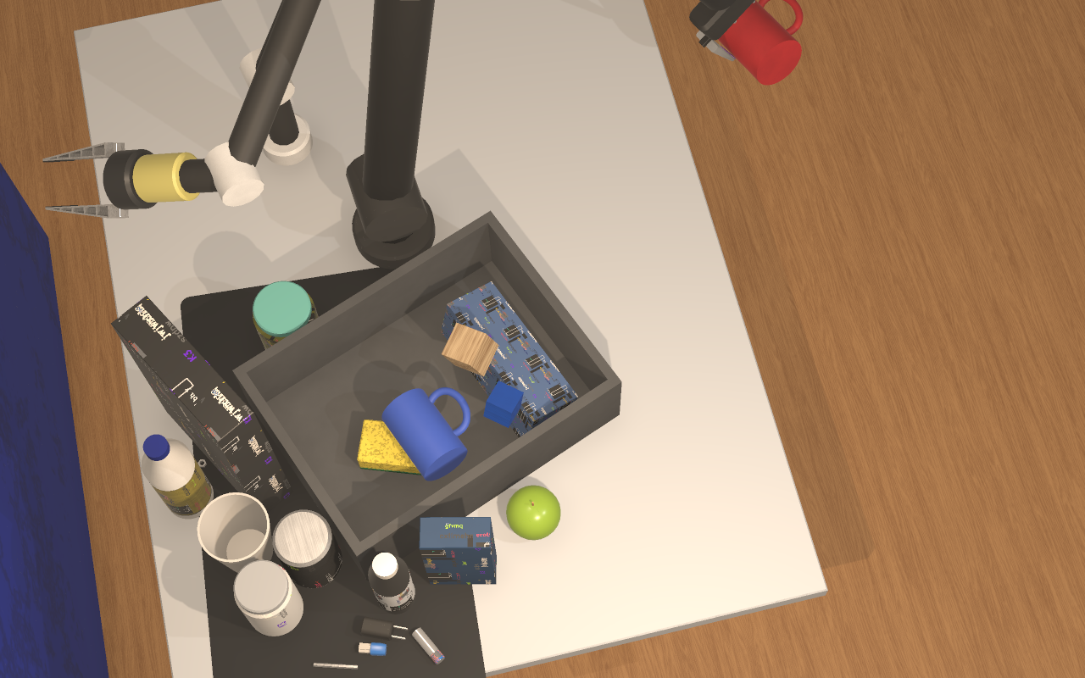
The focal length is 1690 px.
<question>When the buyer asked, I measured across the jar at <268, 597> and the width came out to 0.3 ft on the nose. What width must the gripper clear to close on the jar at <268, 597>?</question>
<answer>0.3 ft</answer>
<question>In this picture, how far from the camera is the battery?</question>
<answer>9.3 ft</answer>
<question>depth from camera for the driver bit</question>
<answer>9.4 ft</answer>
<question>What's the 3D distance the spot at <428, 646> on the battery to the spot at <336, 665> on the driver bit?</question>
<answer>0.5 ft</answer>
